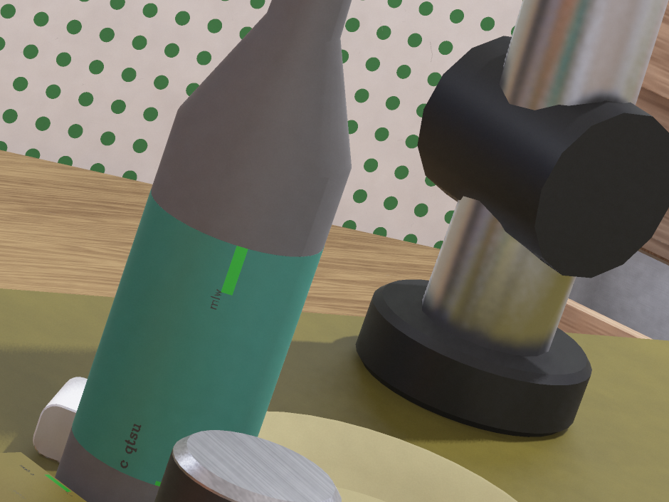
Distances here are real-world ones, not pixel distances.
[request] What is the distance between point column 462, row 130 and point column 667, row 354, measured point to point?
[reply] Roughly 0.28 m.
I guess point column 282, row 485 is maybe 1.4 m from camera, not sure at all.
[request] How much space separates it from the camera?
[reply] Roughly 1.45 m.
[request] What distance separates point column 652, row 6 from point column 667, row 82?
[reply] Roughly 1.2 m.
